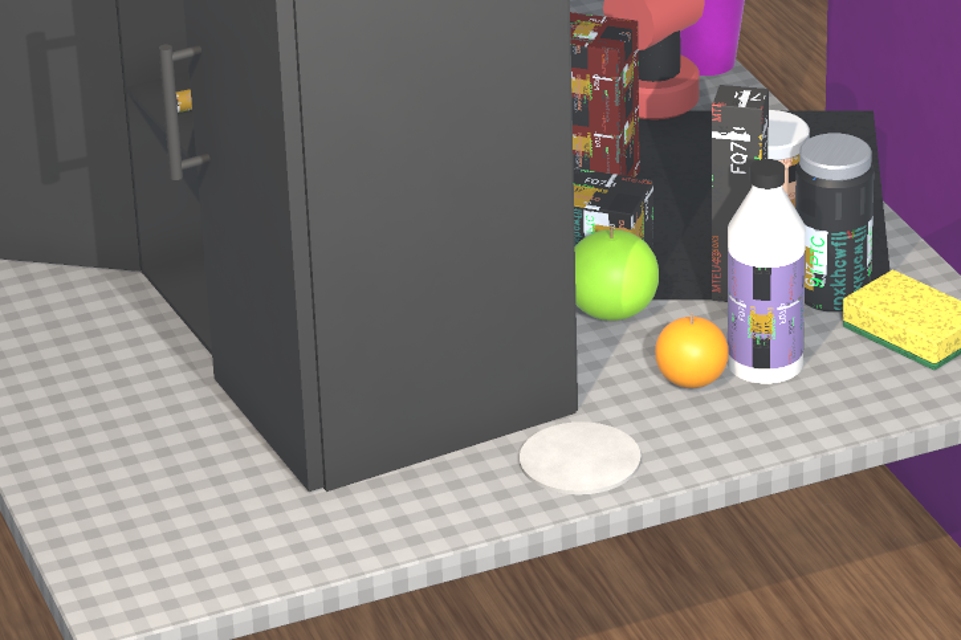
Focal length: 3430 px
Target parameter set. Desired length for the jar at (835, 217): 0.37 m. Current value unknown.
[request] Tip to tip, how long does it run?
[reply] My estimate is 0.16 m.
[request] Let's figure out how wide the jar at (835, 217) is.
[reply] I'd put it at 0.06 m.
